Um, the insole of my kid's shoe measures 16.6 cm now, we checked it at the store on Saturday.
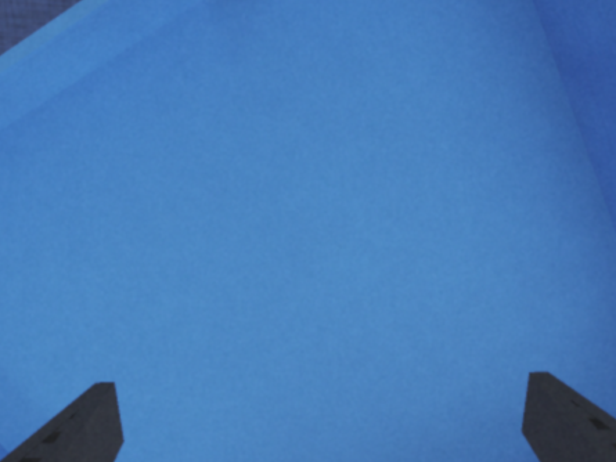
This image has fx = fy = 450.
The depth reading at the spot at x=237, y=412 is 19.3 cm.
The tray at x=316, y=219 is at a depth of 16.3 cm.
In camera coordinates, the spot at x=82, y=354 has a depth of 18.5 cm.
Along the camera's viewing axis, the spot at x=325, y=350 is 18.2 cm out.
